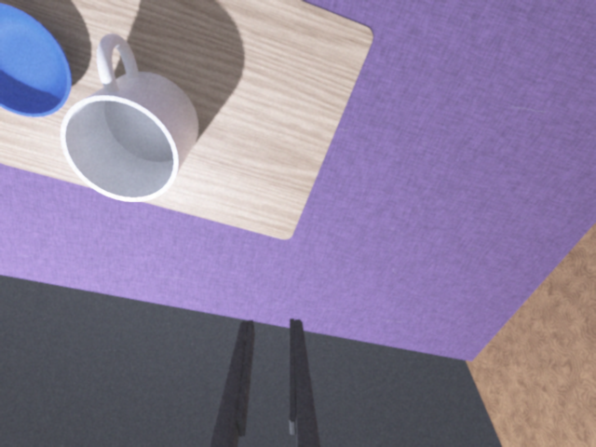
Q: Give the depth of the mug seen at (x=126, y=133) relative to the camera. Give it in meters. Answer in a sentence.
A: The mug seen at (x=126, y=133) sits 0.367 metres from the camera.
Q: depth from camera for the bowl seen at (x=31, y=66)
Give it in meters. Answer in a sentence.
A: The z-distance from the camera to the bowl seen at (x=31, y=66) is 0.331 metres.
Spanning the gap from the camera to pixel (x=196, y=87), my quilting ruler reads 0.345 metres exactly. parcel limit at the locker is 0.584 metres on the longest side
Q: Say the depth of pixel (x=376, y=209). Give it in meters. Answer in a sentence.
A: Pixel (x=376, y=209) sits 0.423 metres from the camera.
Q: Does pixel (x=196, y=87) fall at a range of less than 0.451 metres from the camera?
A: Yes.
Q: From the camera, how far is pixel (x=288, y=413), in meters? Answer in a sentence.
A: The distance between the lens and pixel (x=288, y=413) is 2.43 metres.
